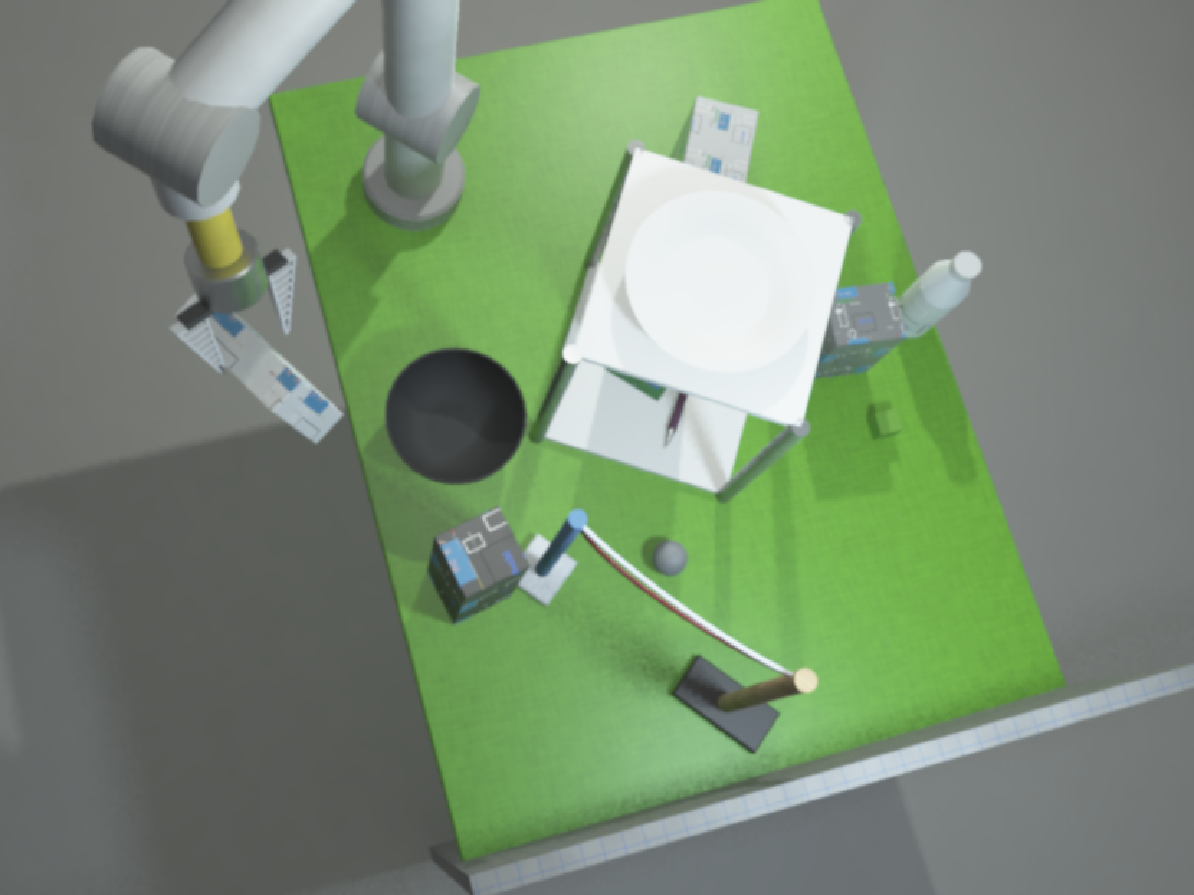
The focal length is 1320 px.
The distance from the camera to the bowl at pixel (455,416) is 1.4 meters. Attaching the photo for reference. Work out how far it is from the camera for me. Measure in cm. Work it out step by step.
Distance from the camera = 140.0 cm, as given
So the depth is 140.0 cm.
